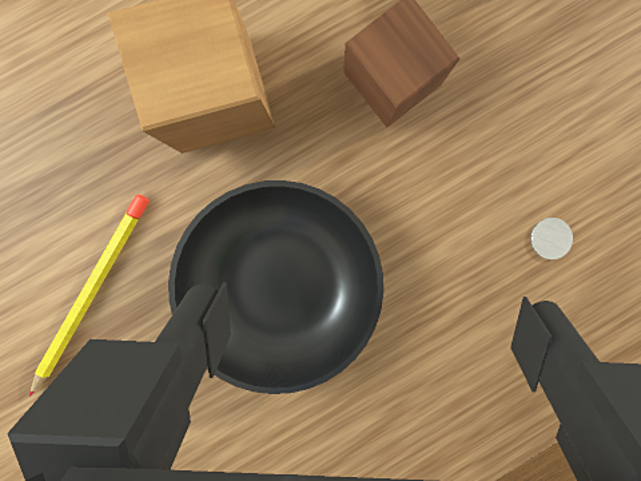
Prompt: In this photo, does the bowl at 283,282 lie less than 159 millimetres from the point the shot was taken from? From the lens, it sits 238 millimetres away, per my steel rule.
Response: no

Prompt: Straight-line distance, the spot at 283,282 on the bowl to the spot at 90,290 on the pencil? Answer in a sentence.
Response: It comes to 99 millimetres.

